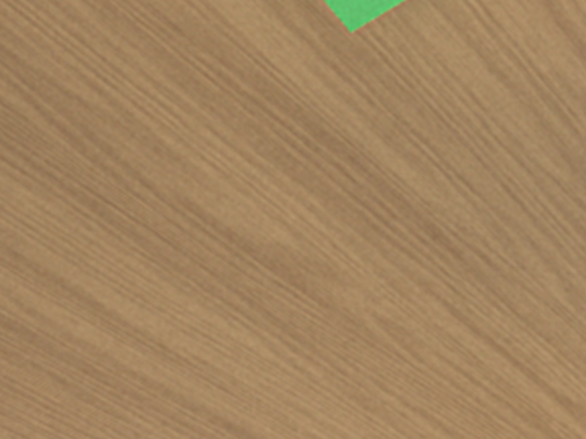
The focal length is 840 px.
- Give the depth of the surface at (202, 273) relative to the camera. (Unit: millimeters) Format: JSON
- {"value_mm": 358}
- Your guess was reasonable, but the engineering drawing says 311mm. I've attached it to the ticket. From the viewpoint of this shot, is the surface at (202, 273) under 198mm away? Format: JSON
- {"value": false}
